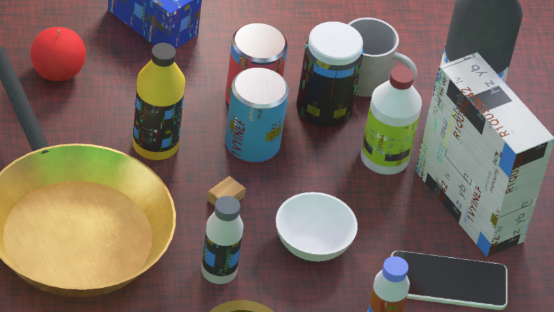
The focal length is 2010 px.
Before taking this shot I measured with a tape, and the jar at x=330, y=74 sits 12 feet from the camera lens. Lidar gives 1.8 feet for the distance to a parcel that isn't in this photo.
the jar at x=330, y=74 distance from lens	12 feet
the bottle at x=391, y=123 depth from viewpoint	11.8 feet
